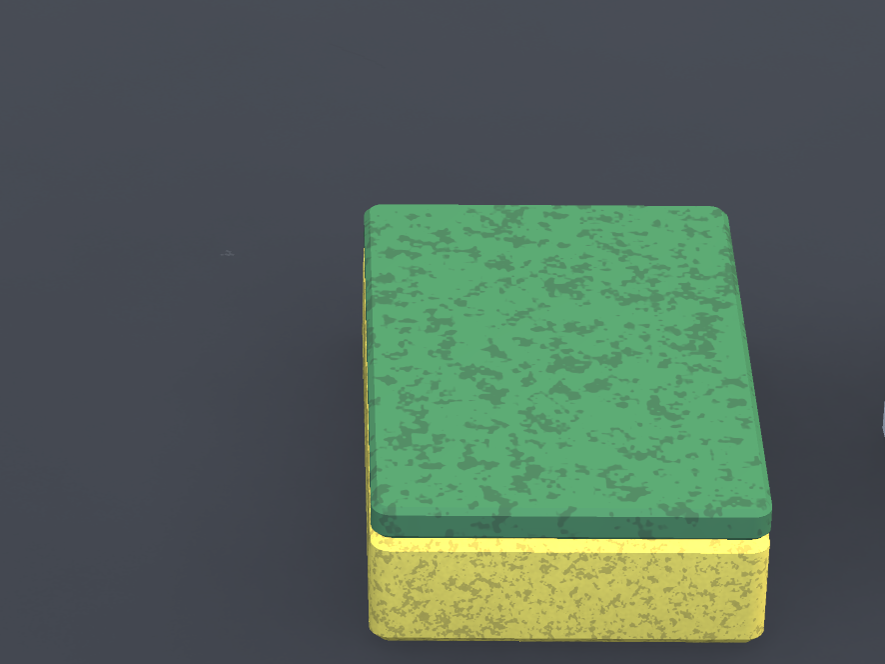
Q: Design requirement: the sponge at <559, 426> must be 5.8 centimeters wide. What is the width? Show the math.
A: Distance from the camera ≈ 79.8 cm
Opposite edges: (365, 422), (759, 424)
Apparent span = √((759 - 365)² + (424 - 422)²) = 394 px
Focal length ≈ 4790 px
Physical span = distance from the camera × apparent span / focal length = 79.8 × 394 / 4790 = 6.6 cm
